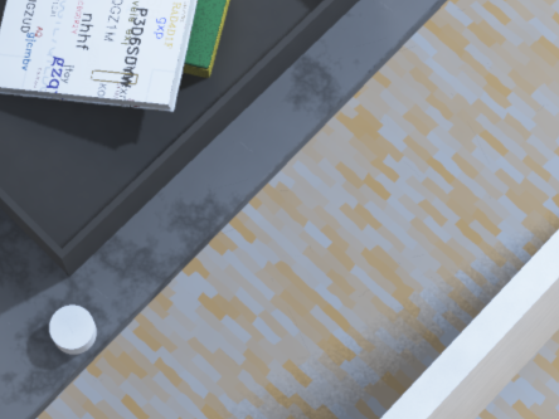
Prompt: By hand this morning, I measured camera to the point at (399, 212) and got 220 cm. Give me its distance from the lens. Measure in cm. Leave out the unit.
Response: 220

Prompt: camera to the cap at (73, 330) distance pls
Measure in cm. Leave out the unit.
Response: 153

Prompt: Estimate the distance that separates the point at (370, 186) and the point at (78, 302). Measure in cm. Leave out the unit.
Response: 71

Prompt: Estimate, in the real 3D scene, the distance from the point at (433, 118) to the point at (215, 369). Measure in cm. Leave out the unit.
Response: 38

